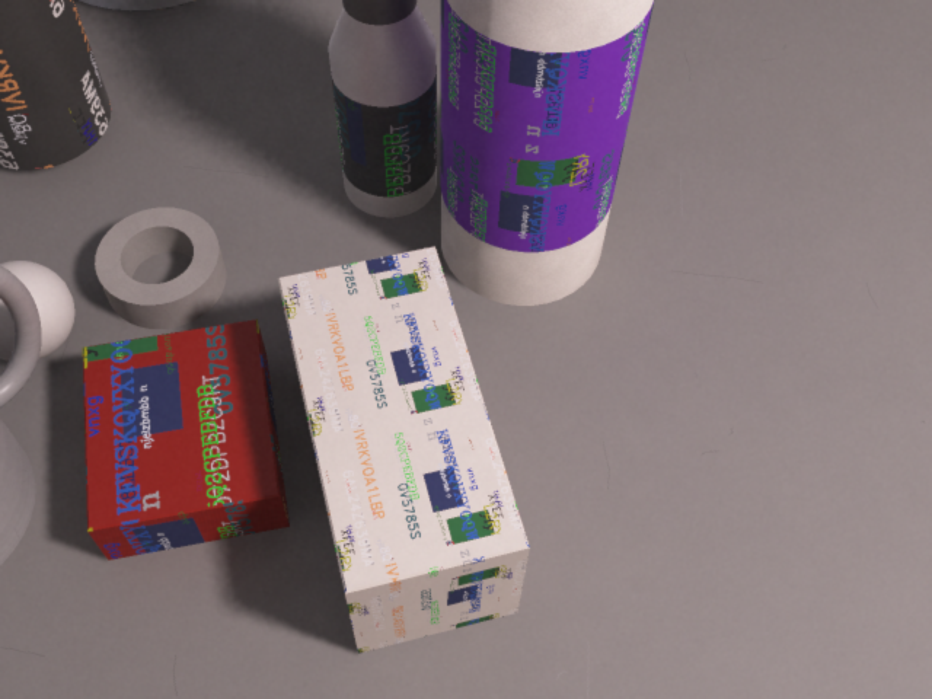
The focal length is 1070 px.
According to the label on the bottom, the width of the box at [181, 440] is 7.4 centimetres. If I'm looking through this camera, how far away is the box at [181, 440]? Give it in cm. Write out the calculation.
Physical size ~ 7.4 cm (as stated)
Opposite edges: (86, 455), (275, 424)
Size in the image = sqrt((275 - 86)**2 + (455 - 424)**2) = 192 px
Depth = focal length * physical size / size in the image = 1070 * 7.4 / 192 = 41.2 cm
